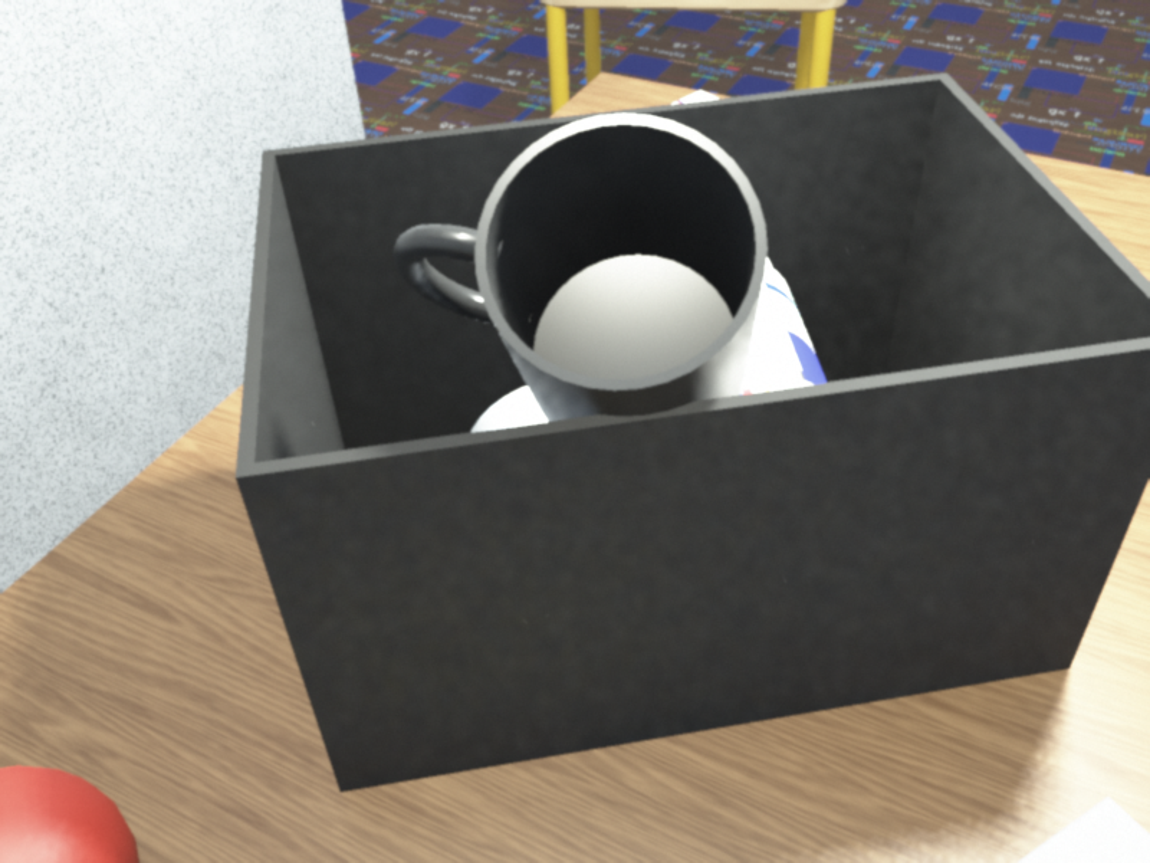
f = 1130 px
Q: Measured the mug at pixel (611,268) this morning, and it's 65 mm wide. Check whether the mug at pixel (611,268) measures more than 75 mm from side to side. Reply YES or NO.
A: NO
